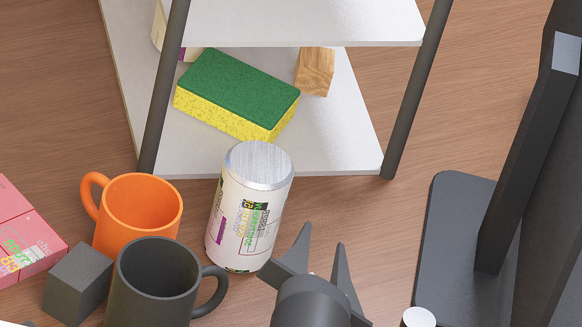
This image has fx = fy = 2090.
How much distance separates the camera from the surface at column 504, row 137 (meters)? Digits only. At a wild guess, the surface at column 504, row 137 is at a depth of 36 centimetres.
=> 2.22
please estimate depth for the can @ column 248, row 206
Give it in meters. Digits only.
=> 1.93
